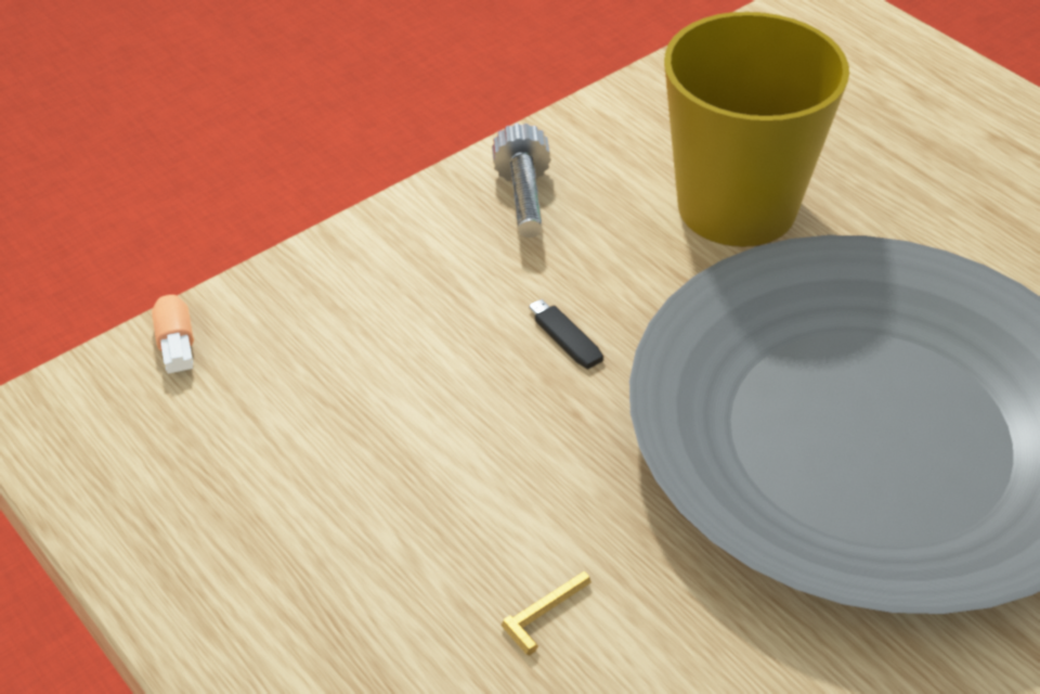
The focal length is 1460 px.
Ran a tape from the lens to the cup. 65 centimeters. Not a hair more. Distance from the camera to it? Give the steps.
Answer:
Distance from the camera ≈ 65.0 cm (given)
There's nothing to calculate: the depth is 65.0 cm.
